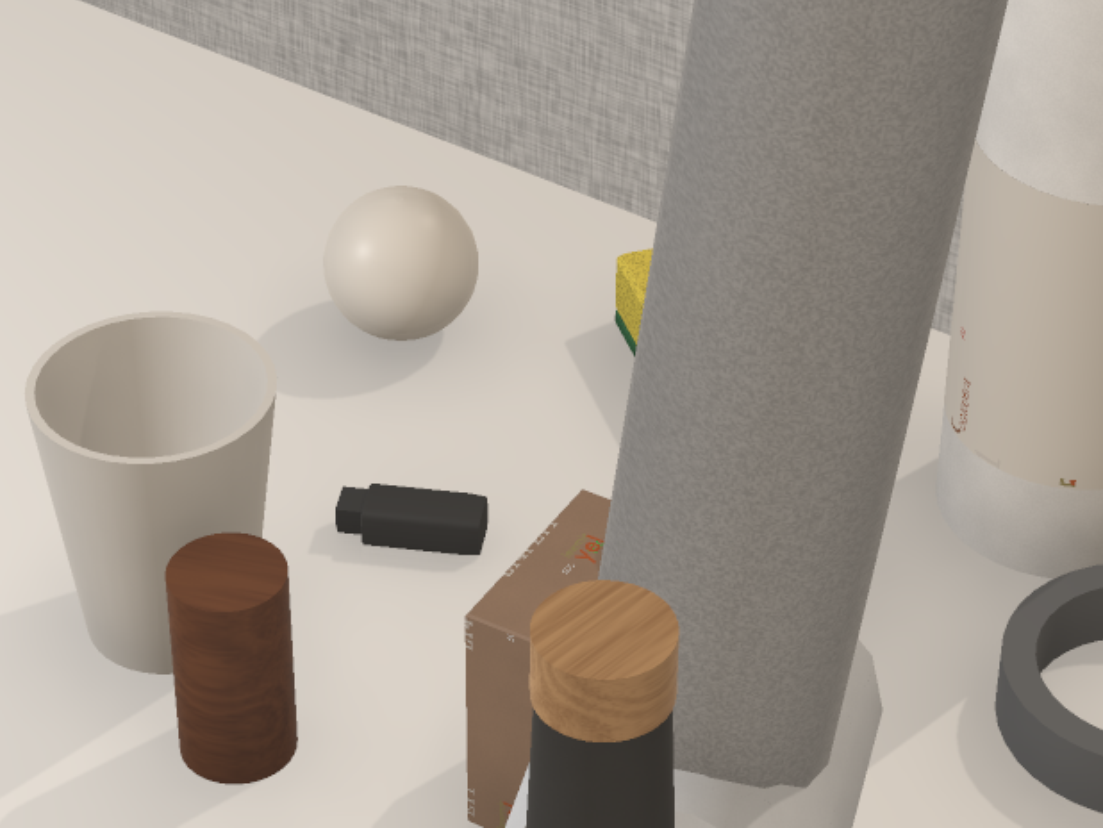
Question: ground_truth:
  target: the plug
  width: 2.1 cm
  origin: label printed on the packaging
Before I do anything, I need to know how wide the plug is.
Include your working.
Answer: True span: about 2.1 cm (from the question)
No estimate is needed, so the answer is 2.1 cm.
